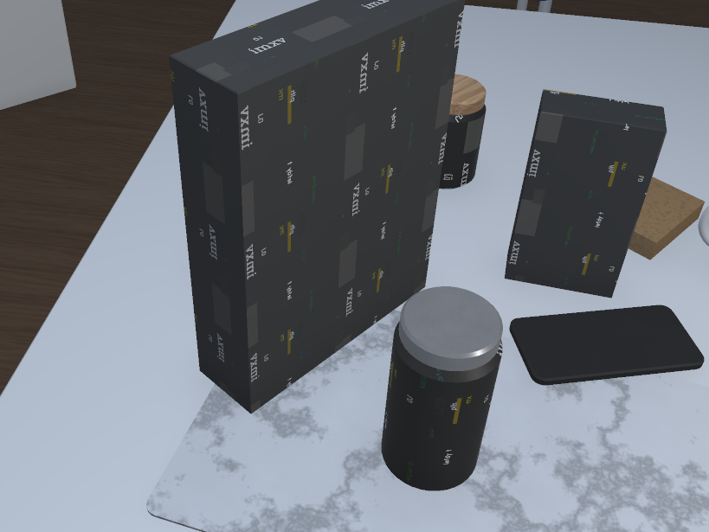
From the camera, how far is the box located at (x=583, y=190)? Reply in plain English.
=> The box located at (x=583, y=190) sits 0.681 m from the camera.
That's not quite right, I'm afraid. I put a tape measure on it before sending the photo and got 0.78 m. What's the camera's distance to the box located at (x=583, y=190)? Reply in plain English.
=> In camera coordinates, the box located at (x=583, y=190) has a depth of 0.78 m.
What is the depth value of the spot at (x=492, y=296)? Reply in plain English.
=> The camera is separated from the spot at (x=492, y=296) by 0.847 m.
